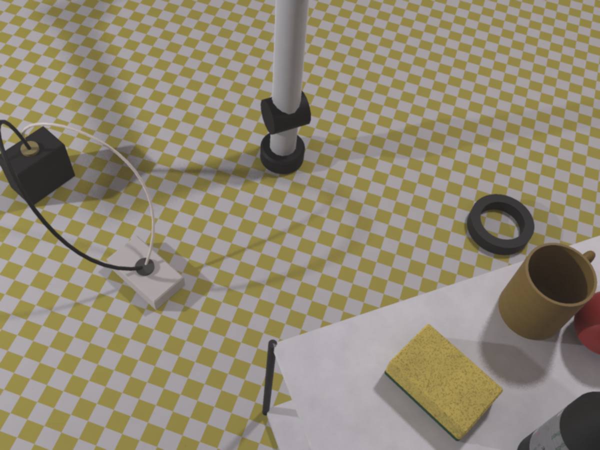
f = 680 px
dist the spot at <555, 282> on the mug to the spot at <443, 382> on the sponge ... 19.8 cm.
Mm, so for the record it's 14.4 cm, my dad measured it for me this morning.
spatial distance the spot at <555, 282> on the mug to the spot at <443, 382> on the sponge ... 14.4 cm.
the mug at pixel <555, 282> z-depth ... 57.8 cm.
